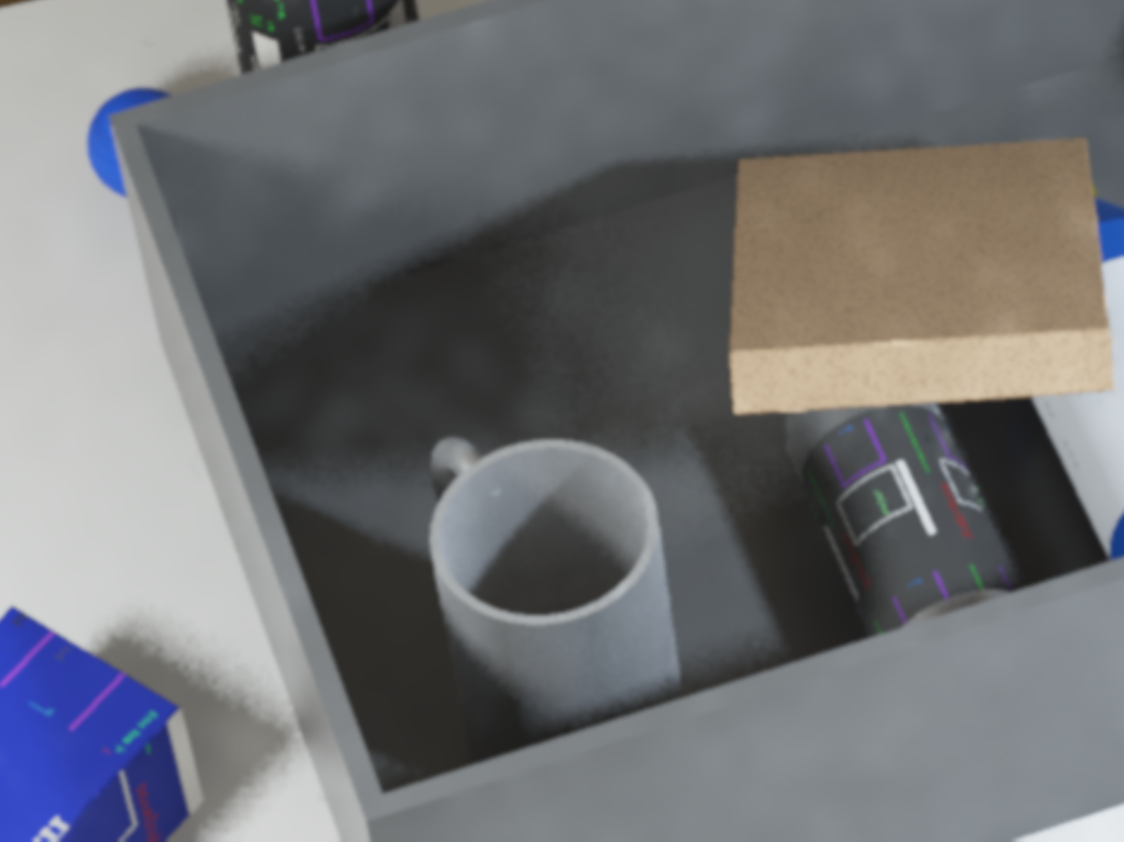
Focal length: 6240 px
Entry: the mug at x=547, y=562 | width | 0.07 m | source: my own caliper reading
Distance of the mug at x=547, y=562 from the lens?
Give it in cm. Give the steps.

Real size = 7.0 cm (from the question)
Endpoints: (443, 604), (661, 564)
Size in pixels = √((661 - 443)² + (604 - 564)²) = 222 px
Distance from the camera = focal length × real size / size in pixels = 6240 × 7.0 / 222 = 196.8 cm
